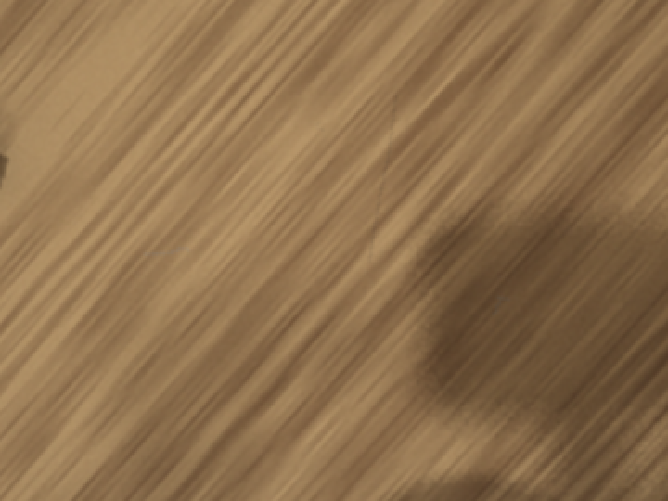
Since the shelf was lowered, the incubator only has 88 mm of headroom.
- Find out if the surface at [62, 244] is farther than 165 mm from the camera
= nope
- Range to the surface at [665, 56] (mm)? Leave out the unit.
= 130
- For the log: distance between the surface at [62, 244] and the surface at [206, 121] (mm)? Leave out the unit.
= 43
